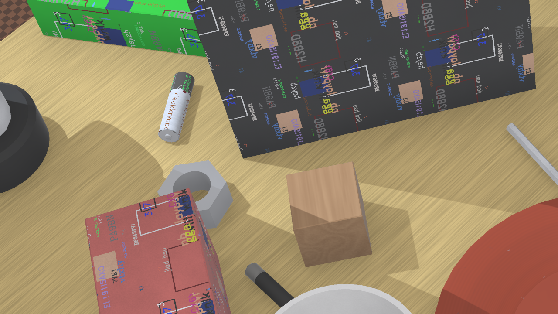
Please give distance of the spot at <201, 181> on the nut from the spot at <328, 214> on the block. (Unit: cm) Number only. 11
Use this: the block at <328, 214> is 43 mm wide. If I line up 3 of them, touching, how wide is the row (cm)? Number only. 12.9
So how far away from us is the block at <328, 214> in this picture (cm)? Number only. 79.5
